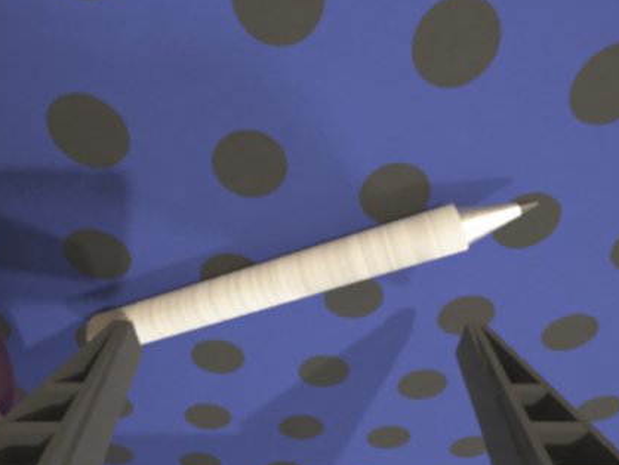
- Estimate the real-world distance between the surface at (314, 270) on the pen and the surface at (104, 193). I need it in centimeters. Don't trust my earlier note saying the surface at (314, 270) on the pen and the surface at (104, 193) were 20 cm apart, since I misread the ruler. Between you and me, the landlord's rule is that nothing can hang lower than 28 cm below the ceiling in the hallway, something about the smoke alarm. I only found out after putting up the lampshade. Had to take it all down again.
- 5.1 cm
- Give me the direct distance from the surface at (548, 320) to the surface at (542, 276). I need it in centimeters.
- 1.9 cm
